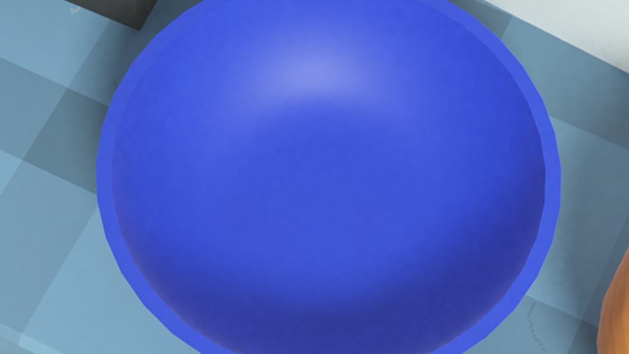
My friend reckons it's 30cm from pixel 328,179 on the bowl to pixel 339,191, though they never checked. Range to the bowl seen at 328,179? About 33.9cm.
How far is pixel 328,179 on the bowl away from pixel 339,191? Somewhere around 0.4cm.
